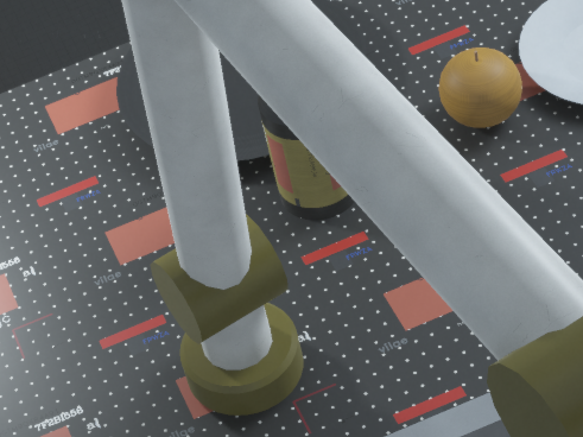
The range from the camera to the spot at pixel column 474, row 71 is 5 feet.
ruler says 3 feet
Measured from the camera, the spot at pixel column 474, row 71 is 3 feet away.
